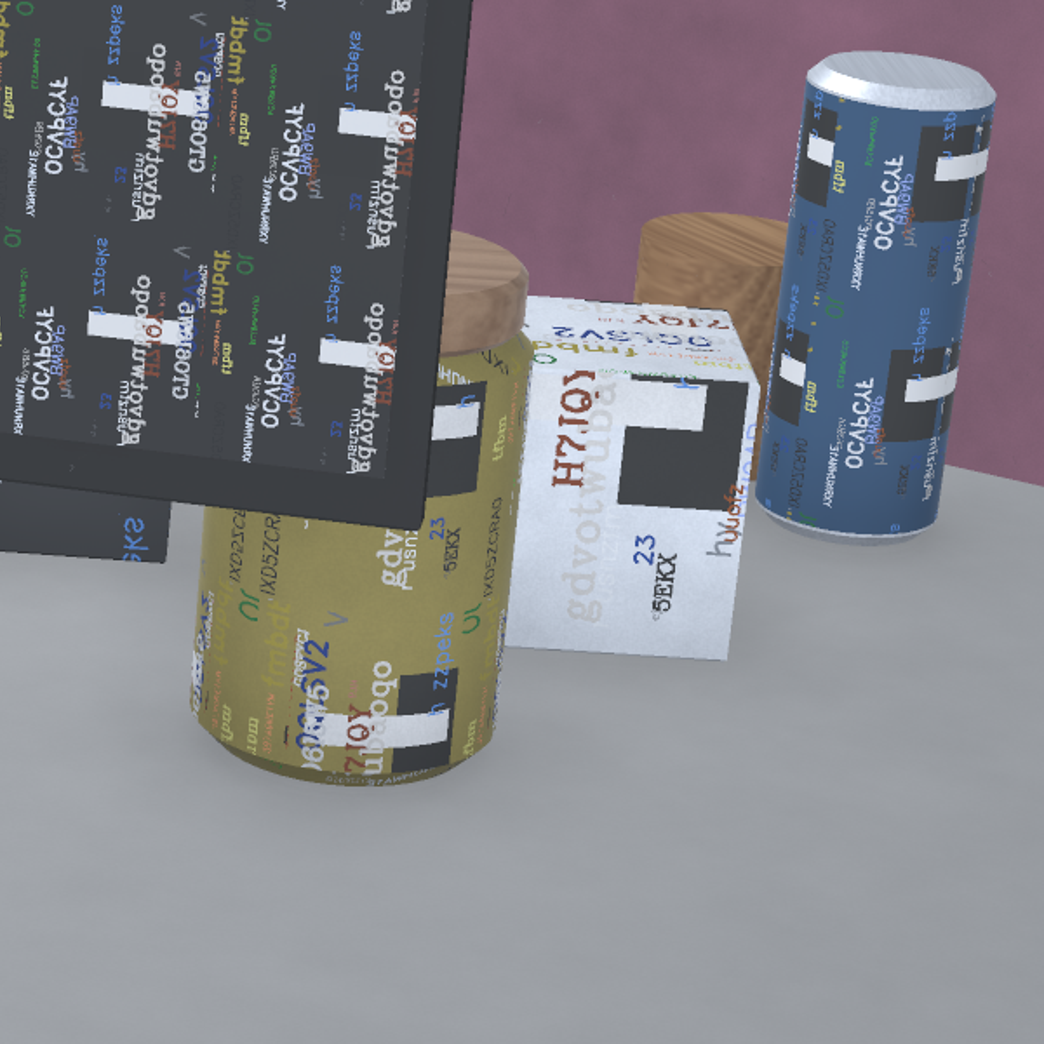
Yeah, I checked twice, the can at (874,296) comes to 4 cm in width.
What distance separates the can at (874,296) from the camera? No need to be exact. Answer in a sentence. The depth is 83 cm.
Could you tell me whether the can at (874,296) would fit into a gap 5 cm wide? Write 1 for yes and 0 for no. 1
